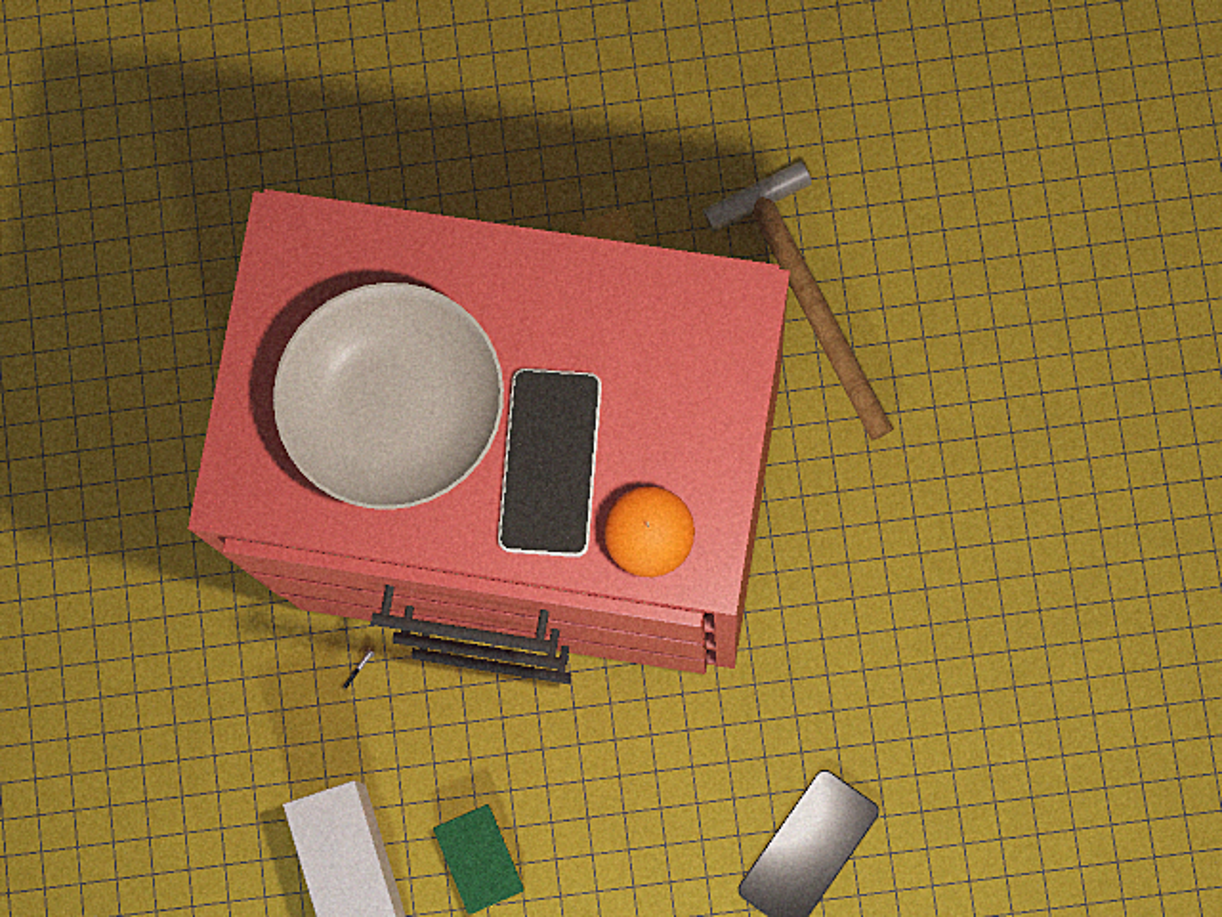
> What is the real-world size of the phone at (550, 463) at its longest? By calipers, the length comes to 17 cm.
I'll go with the given 17 cm.
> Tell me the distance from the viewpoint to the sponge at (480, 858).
The depth is 280 cm.
